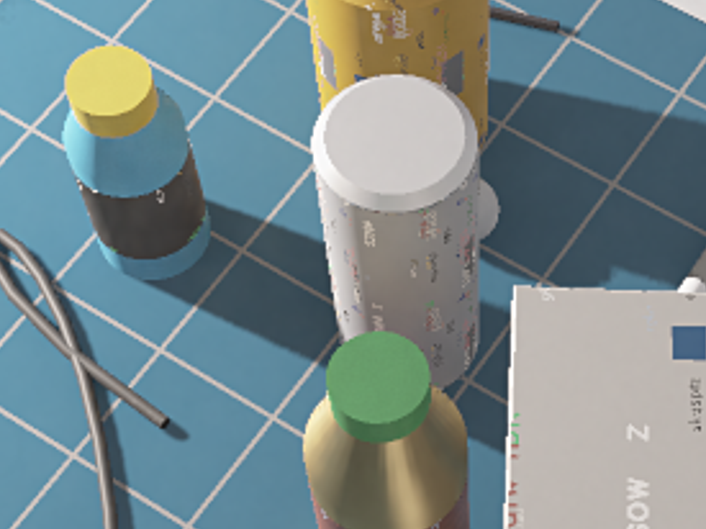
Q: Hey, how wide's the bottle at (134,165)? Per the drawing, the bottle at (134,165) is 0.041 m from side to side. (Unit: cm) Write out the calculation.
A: Actual span ≈ 4.1 cm (your figure)
Answer: 4.1 cm
